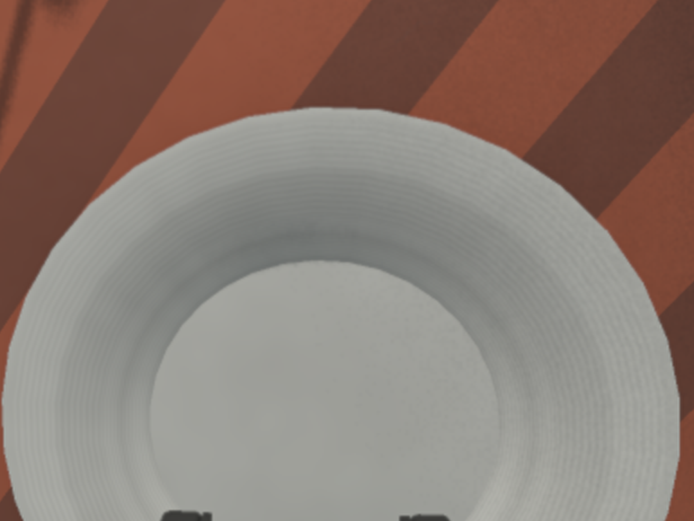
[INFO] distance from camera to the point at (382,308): 14 cm
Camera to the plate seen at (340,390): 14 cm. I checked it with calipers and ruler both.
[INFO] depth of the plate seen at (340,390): 14 cm
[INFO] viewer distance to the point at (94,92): 12 cm
